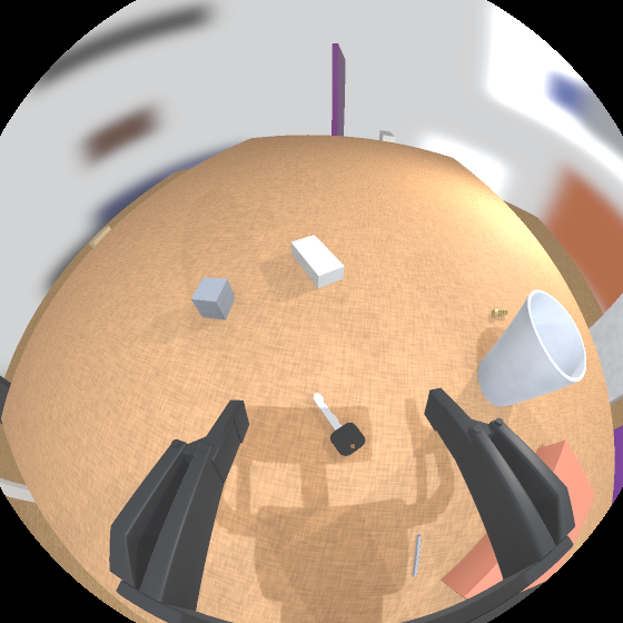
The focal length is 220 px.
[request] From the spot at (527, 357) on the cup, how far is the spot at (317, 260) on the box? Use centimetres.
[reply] 21.4
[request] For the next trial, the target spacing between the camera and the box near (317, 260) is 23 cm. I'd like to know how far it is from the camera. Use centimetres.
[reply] 23.3
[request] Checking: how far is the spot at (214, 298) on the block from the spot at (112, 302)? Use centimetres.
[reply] 20.7
